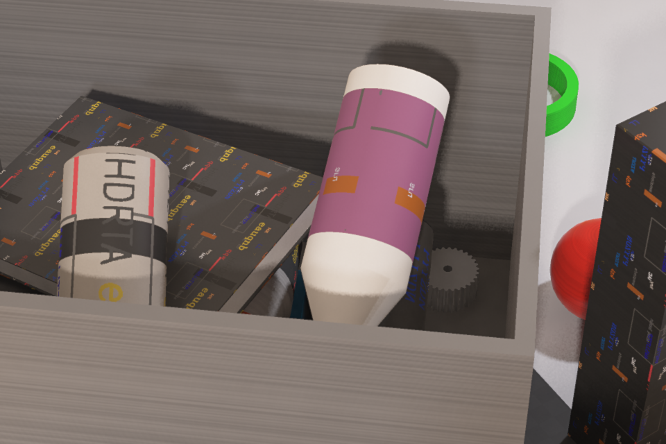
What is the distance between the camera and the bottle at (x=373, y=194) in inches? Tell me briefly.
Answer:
Roughly 30.7 in from the viewpoint.
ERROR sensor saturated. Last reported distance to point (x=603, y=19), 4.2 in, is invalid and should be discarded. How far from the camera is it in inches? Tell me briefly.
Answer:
Roughly 50.4 in from the viewpoint.
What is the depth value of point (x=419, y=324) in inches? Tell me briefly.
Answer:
Roughly 32.6 in from the viewpoint.
